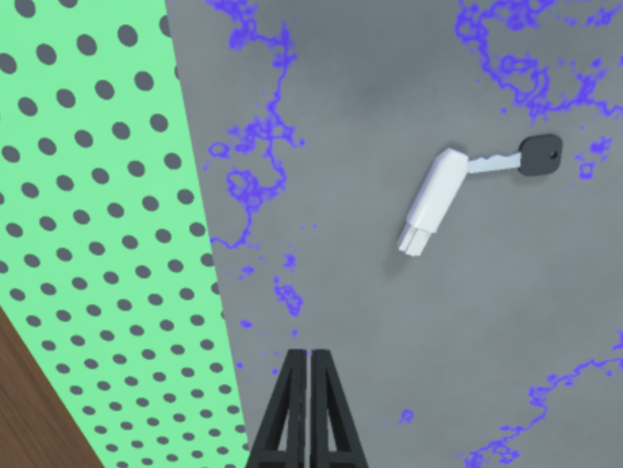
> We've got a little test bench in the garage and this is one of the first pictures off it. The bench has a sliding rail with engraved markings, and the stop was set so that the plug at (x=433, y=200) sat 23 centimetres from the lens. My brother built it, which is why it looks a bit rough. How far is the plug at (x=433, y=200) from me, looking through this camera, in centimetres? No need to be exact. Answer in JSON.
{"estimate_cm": 23}
